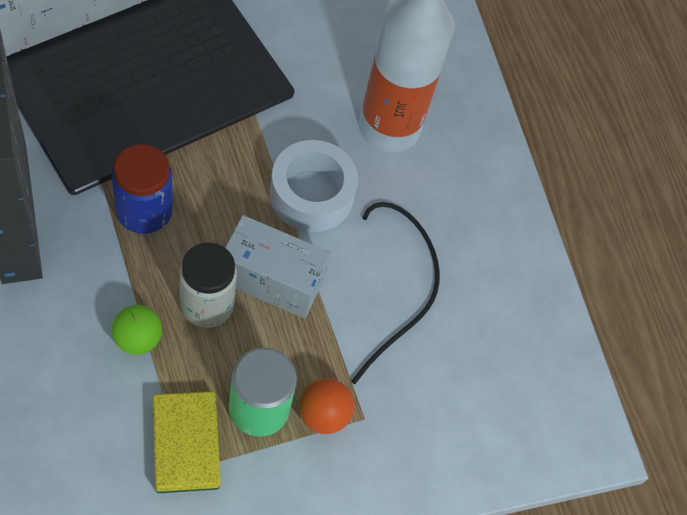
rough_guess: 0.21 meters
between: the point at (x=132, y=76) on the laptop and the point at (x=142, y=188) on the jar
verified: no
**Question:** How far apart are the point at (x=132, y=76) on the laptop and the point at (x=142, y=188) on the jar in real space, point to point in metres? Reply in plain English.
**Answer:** approx 0.26 meters

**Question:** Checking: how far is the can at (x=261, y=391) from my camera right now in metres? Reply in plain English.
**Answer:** Roughly 1.33 meters.

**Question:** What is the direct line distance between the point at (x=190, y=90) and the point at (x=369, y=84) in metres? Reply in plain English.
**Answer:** About 0.25 meters.

